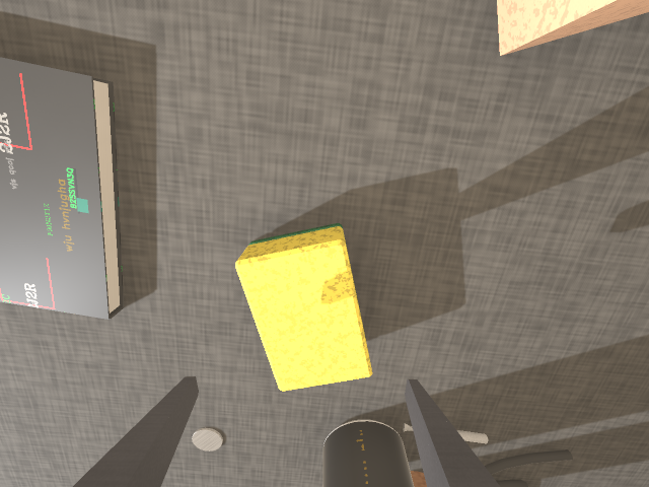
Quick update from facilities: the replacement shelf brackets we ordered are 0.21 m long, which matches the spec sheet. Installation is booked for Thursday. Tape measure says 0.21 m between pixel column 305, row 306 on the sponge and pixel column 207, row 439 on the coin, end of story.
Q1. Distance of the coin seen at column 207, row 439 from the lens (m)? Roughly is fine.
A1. 0.29 m

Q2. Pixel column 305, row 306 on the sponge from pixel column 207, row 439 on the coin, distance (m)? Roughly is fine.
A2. 0.21 m

